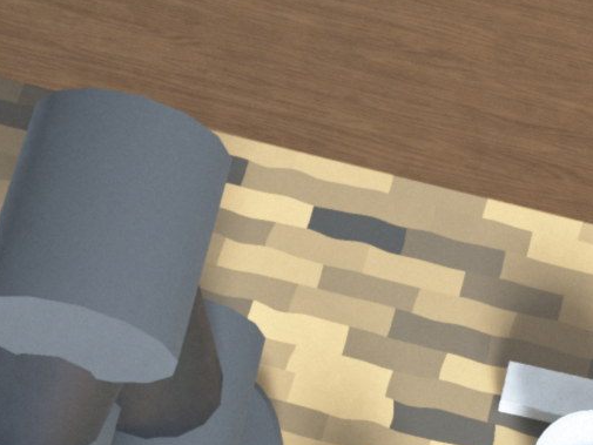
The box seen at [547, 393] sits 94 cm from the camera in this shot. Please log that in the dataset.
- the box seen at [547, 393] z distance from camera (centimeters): 94
